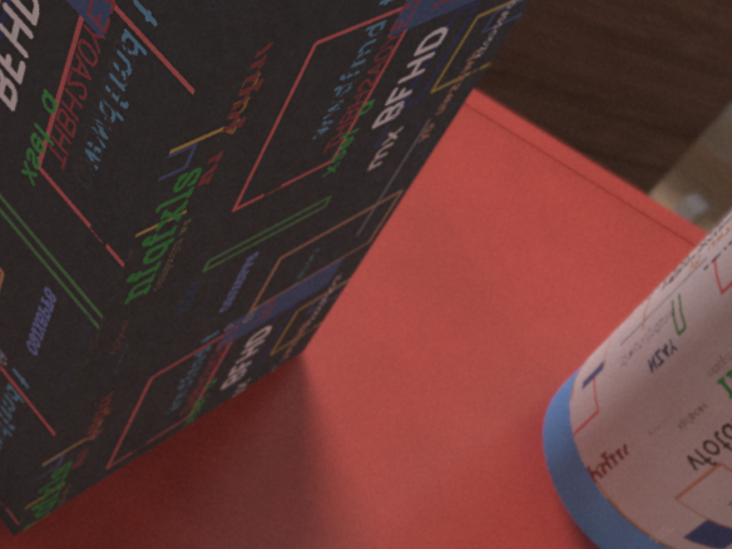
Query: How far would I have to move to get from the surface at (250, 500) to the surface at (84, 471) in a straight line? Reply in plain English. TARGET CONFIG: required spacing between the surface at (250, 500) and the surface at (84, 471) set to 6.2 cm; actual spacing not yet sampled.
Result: ~4.5 cm
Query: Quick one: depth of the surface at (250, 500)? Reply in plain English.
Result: 29.1 cm or so.
